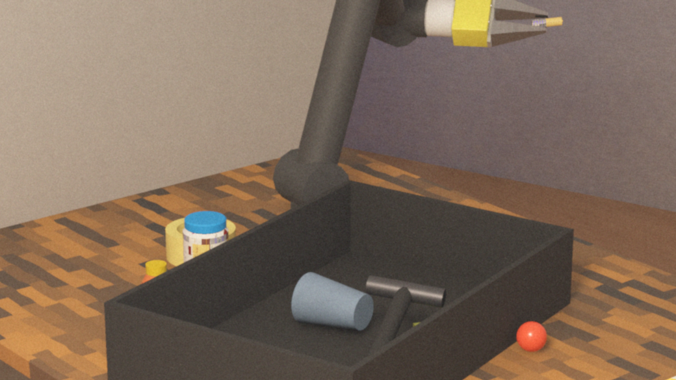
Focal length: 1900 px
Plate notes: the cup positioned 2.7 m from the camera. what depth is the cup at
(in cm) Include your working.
Distance ≈ 270.0 cm (from the question)
So the depth is 270.0 cm.
